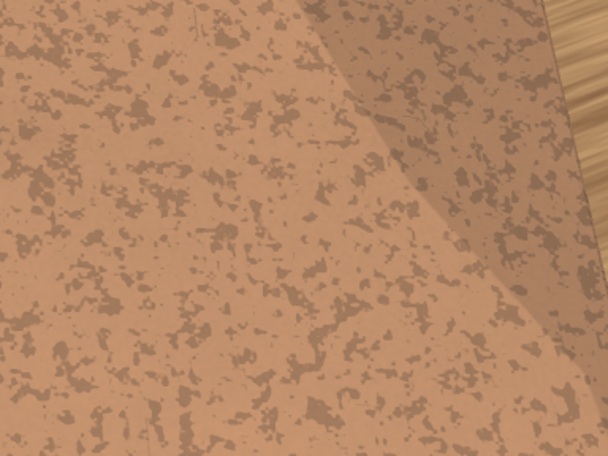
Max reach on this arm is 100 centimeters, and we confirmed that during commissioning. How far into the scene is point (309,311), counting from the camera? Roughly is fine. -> Close to 25 centimeters.
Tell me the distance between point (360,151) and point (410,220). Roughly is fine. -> They're about 1 centimeter apart.
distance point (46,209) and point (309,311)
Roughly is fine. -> I'd say 3 centimeters.
